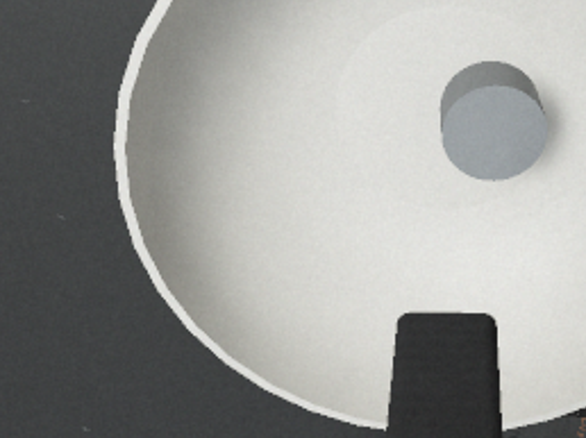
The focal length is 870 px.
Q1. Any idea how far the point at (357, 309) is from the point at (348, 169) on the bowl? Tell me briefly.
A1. Looks like 0.052 meters.

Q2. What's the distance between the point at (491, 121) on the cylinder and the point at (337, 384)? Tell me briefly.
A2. Approximately 0.108 meters.

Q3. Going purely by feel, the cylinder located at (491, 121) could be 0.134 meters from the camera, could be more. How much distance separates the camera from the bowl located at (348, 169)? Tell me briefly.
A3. 0.317 meters or so.

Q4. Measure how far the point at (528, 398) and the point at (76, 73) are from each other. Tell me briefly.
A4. Roughly 0.193 meters.

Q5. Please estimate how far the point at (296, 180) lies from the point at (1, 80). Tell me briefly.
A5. That's roughly 0.105 meters.

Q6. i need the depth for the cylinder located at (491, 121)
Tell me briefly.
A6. It's roughly 0.277 meters from the lens.

